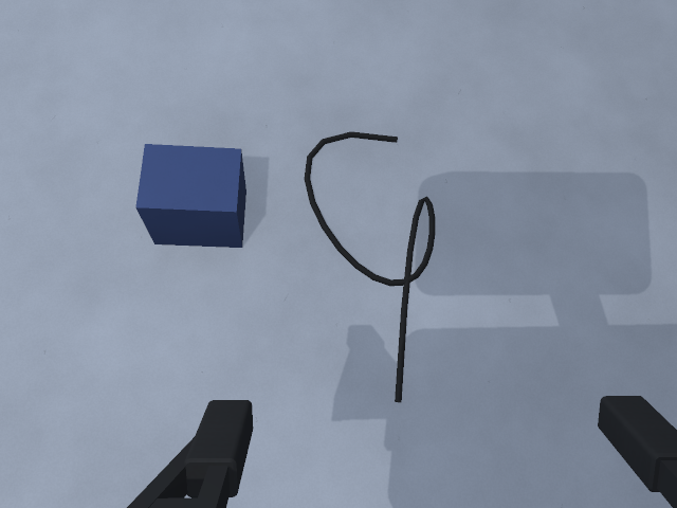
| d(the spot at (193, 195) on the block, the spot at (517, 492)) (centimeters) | 18.8 |
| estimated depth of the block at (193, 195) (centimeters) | 26 |
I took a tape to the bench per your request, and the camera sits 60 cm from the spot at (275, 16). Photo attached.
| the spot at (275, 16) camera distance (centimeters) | 60 |
